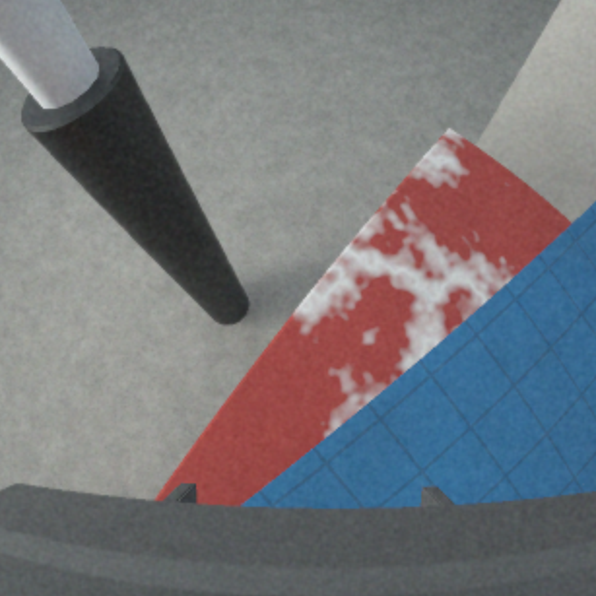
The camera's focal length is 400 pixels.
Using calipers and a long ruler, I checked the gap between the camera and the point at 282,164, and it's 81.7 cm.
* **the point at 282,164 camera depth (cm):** 81.7
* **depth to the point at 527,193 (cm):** 19.2
